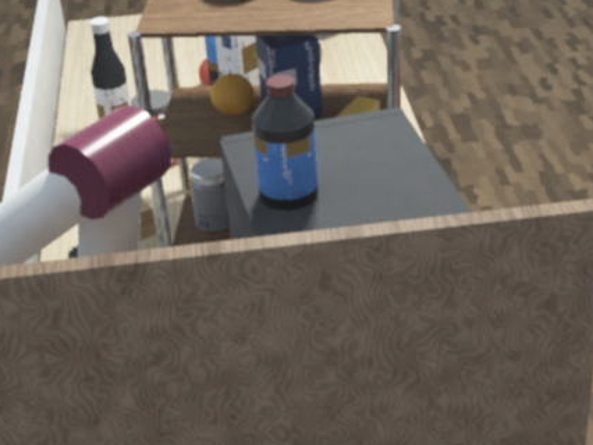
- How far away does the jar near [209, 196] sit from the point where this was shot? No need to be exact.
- about 1.8m
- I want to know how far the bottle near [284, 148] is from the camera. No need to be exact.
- about 1.3m
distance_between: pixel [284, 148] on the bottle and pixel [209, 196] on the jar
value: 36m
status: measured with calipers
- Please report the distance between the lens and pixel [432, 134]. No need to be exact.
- about 3.3m
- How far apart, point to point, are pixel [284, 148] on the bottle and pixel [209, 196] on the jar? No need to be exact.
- 36m can't be right. It looks like about 0.5m.
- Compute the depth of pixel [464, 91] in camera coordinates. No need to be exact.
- about 3.5m
